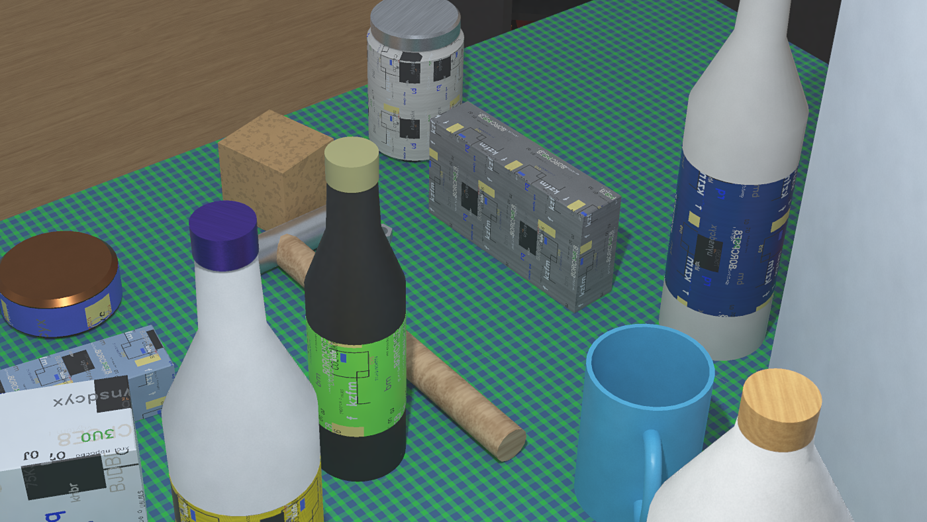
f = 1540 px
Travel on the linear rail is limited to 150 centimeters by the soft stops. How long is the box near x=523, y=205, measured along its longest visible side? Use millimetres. around 169 mm
